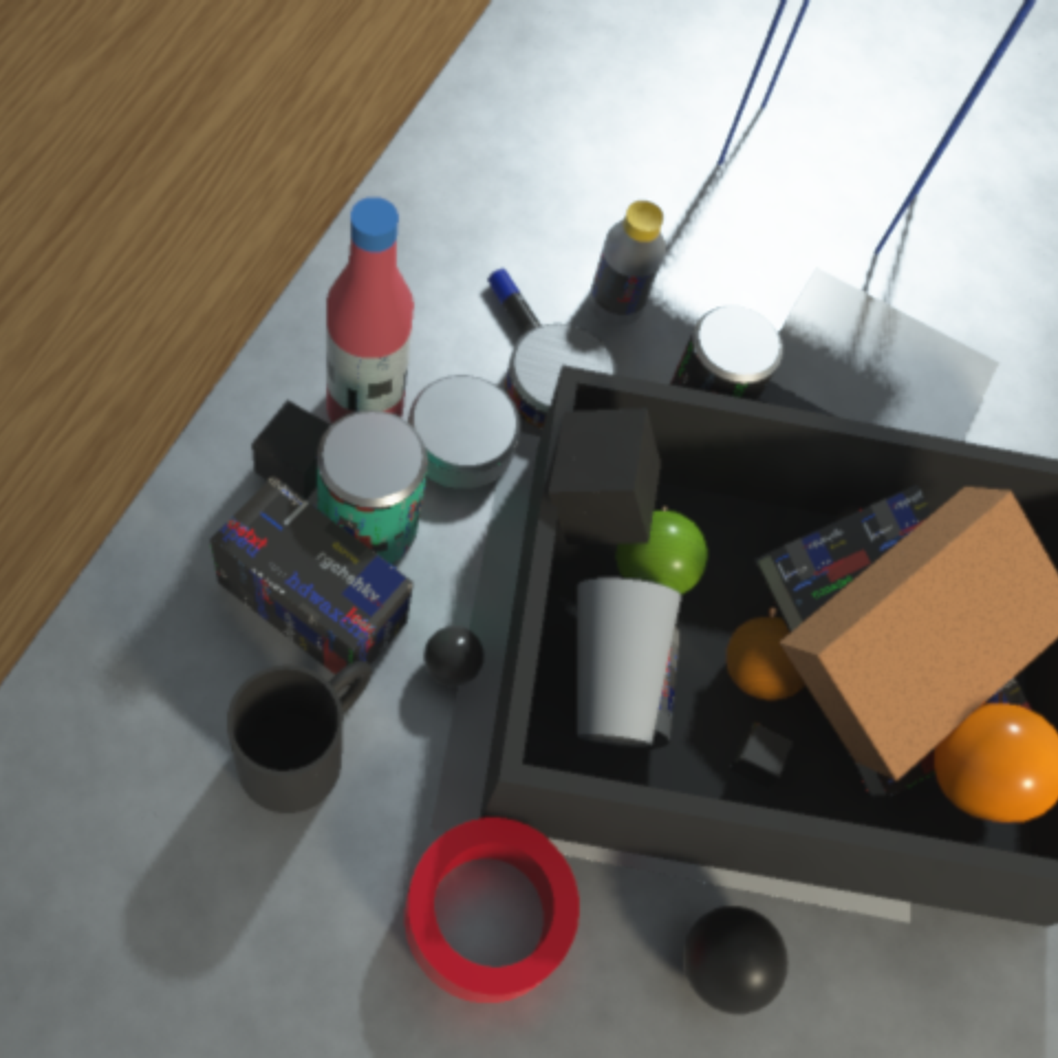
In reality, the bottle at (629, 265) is 0.045m wide.
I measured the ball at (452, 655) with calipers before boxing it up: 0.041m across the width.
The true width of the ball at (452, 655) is 0.041m.
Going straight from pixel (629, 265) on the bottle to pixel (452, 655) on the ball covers 0.341m.
